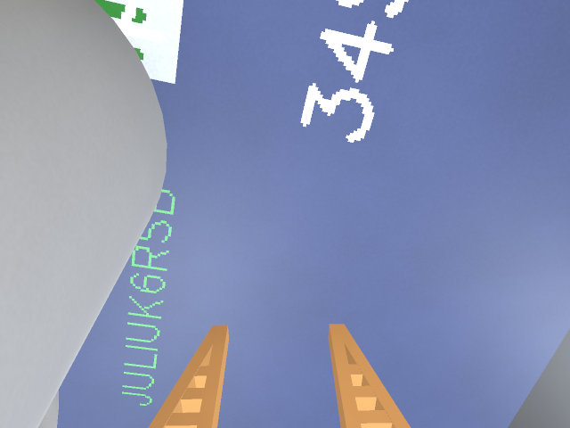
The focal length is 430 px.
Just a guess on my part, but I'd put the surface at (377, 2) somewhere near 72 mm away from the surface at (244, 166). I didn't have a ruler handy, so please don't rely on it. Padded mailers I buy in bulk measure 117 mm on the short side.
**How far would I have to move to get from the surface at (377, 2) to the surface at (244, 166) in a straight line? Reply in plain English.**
I get 50 mm.

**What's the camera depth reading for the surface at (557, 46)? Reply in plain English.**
Around 104 mm.

